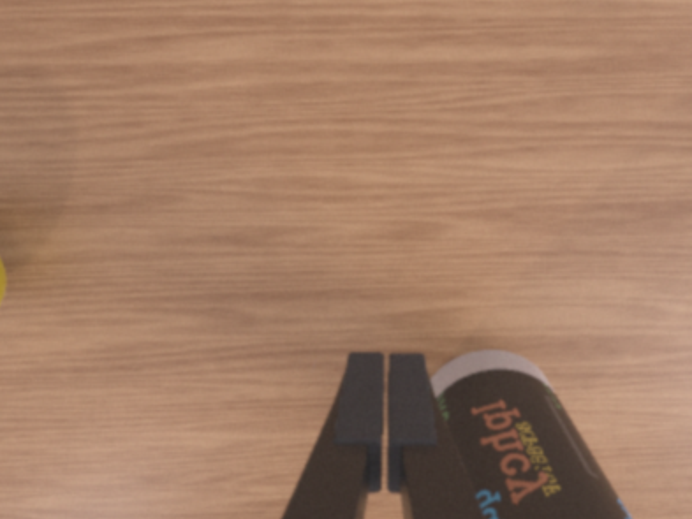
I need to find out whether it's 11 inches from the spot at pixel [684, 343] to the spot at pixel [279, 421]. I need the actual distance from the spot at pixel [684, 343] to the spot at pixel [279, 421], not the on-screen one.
I get 6.9 inches.

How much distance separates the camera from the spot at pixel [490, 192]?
Roughly 7 inches.

